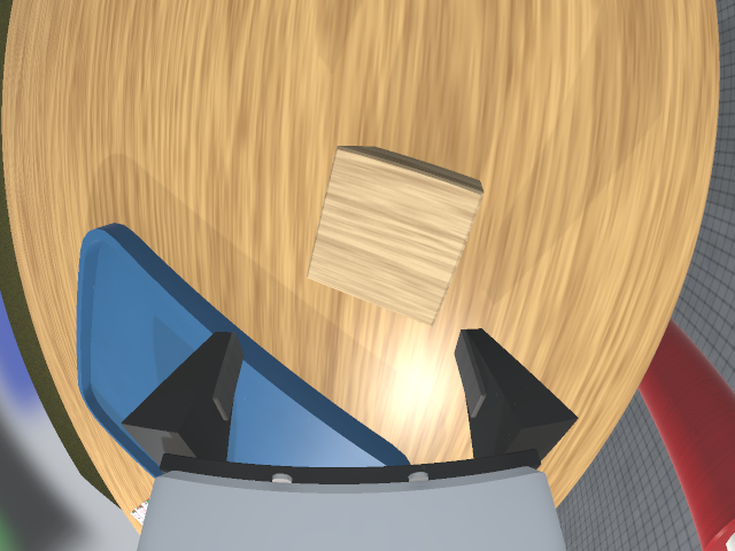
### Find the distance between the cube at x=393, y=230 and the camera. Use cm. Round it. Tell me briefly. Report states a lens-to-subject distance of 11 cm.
Using the given value, 11 cm.

